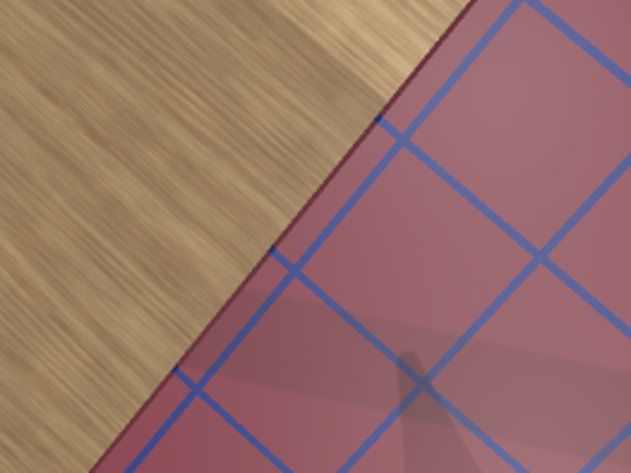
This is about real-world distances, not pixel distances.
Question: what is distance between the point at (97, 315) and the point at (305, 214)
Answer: 79.7 cm

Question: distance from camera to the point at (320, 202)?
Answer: 34.3 cm

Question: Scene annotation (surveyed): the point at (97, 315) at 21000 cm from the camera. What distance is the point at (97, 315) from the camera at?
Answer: About 110.6 cm, going by the photo. Is 21000 cm a typo?

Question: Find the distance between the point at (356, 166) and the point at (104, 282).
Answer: 79.6 cm

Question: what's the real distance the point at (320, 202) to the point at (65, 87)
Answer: 78.9 cm

